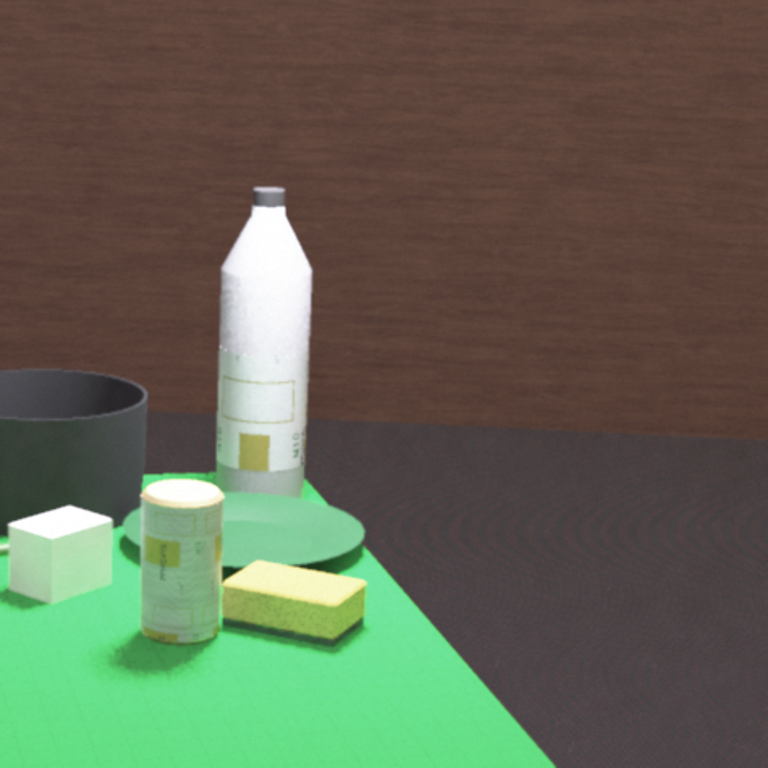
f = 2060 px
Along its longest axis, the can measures 0.13 meters.
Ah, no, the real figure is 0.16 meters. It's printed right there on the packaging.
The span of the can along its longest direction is 0.16 meters.
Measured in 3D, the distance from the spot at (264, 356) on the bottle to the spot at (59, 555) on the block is 0.42 meters.
